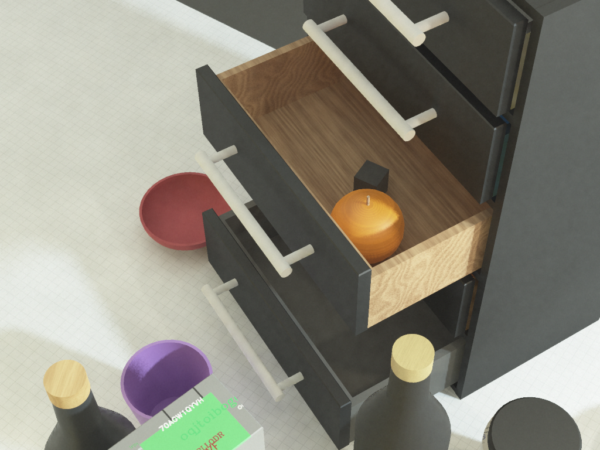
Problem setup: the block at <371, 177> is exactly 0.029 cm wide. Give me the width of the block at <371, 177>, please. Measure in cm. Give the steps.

0.029 cm can't be right, so I'll go by the picture.
Distance: about 94.7 cm
Edge pixels: (356, 175), (388, 177)
Span in pixels = sqrt((388 - 356)^2 + (177 - 175)^2) = 32 px
Focal length: about 1070 px
Real span = distance * span in pixels / focal length = 94.7 * 32 / 1070 = 2.8 cm
